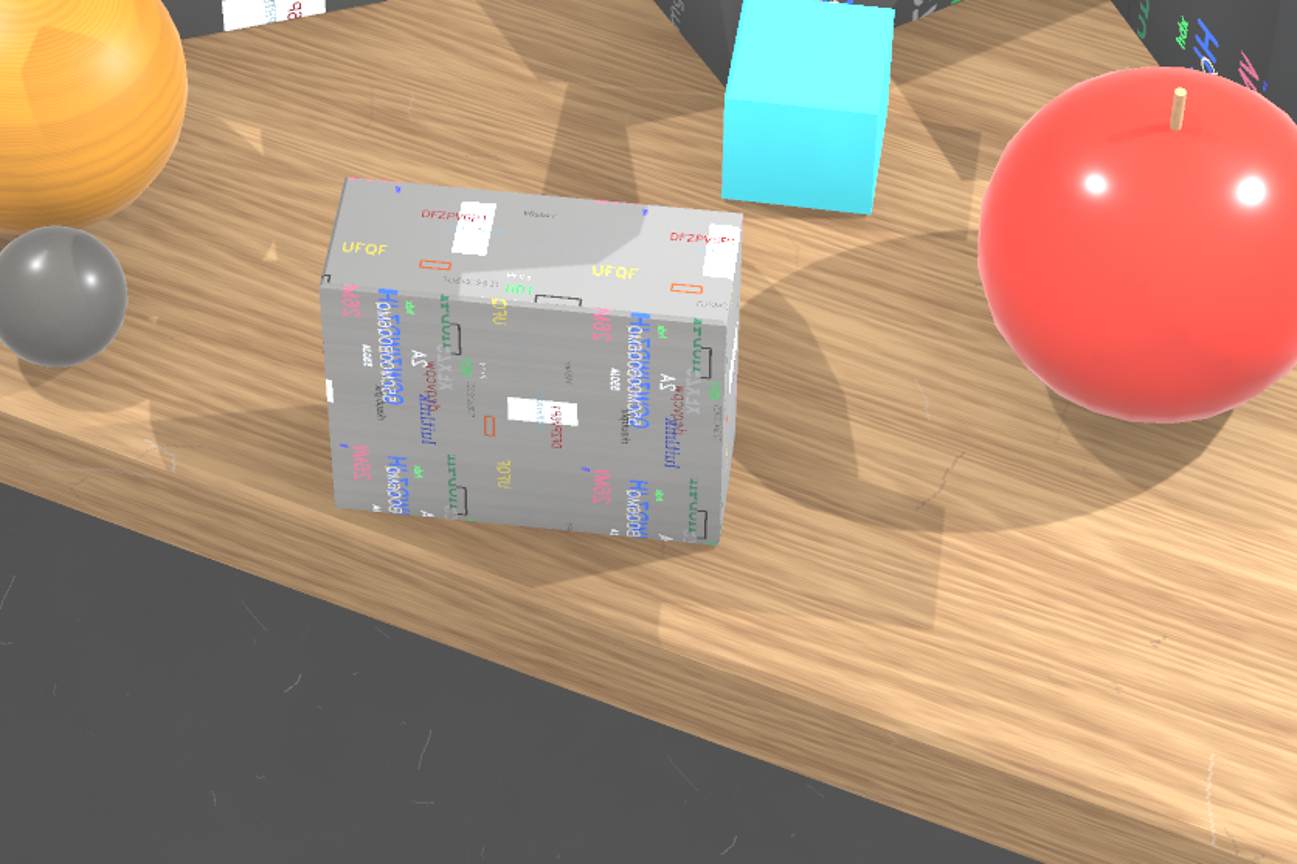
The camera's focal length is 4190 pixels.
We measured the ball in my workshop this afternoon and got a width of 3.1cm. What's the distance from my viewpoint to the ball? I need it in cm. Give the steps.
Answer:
True size ≈ 3.1 cm, as given
Edge pixels: (6, 246), (106, 346)
Size in pixels = √((106 − 6)² + (346 − 246)²) = 141 px
Depth = focal length × true size / size in pixels = 4190 × 3.1 / 141 = 92.1 cm
